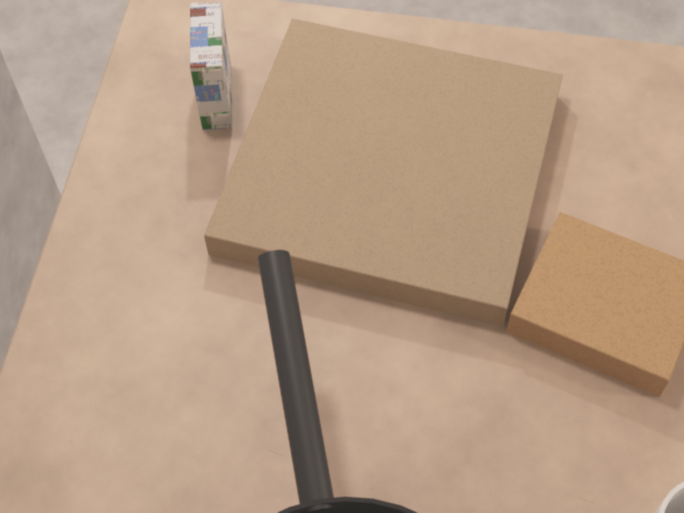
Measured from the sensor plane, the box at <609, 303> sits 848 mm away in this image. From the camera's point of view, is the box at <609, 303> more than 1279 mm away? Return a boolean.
false

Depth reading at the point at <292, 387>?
Depth: 712 mm.

